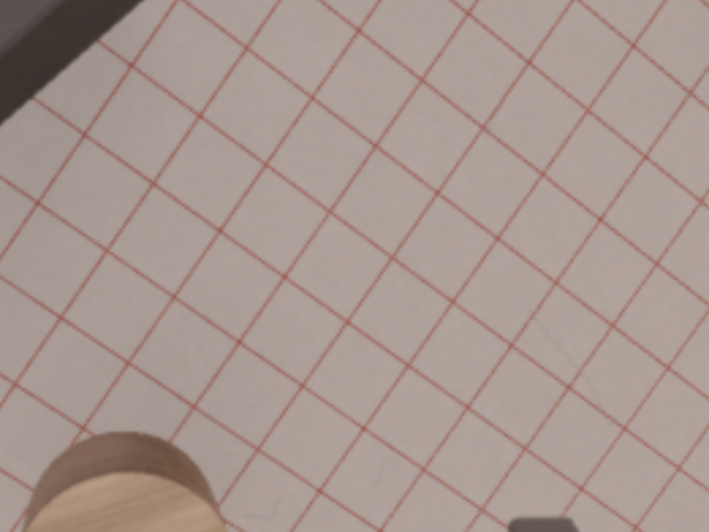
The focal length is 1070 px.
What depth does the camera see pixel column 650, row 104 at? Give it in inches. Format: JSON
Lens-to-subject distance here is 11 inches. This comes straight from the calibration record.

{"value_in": 11}

